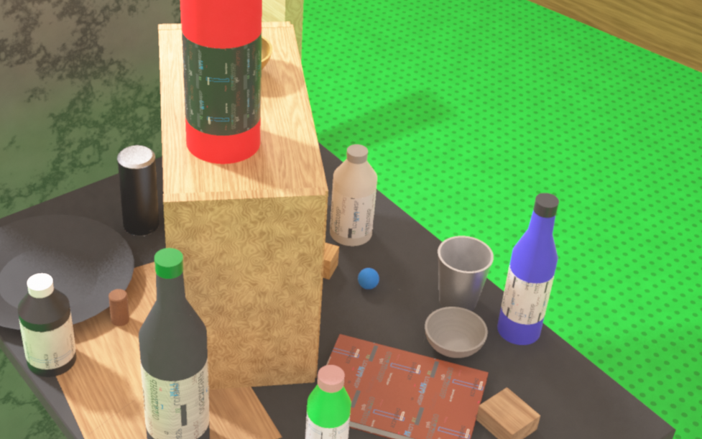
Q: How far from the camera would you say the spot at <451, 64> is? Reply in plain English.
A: The z-distance from the camera to the spot at <451, 64> is 3.57 m.
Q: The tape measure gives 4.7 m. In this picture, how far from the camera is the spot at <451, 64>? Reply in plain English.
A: The spot at <451, 64> has a depth from the camera of 4.7 m.
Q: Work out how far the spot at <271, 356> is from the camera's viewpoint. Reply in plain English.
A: In camera coordinates, the spot at <271, 356> has a depth of 1.86 m.
